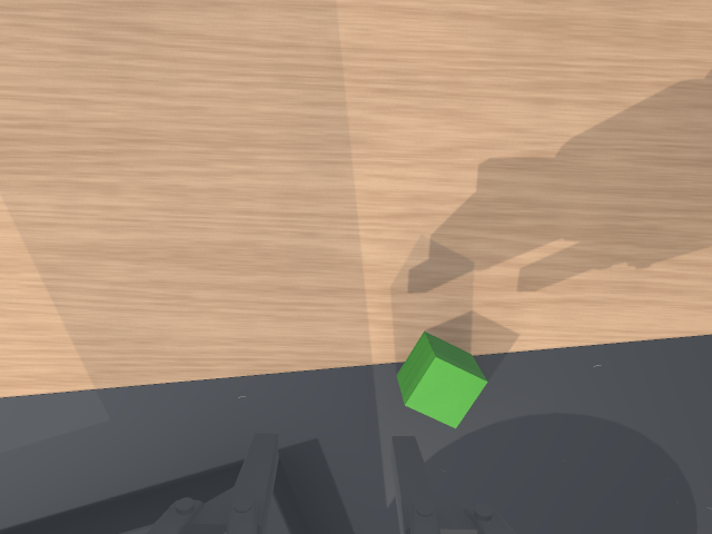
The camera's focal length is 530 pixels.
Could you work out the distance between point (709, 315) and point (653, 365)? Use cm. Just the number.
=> 3.3
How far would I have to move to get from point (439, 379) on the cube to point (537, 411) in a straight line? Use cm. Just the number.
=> 7
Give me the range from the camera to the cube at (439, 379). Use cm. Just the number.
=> 22.6
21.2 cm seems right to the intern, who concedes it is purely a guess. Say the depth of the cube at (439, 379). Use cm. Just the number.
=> 22.6
